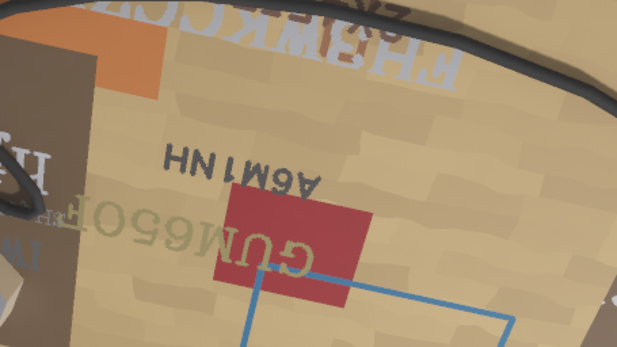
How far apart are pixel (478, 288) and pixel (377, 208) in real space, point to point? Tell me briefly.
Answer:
approx 54 mm
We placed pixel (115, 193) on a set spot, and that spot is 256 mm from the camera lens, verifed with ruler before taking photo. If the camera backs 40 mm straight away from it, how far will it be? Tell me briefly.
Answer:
That would be 296 mm.
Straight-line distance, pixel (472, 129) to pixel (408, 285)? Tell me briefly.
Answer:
It comes to 68 mm.
